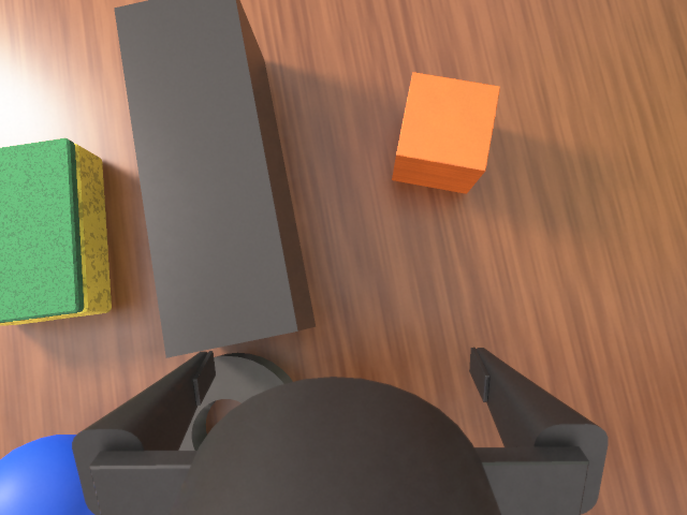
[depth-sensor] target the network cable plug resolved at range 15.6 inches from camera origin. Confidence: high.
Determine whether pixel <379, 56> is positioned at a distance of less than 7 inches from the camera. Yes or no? no
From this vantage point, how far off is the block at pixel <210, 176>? 7.3 inches
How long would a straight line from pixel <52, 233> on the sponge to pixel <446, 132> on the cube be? 7.5 inches
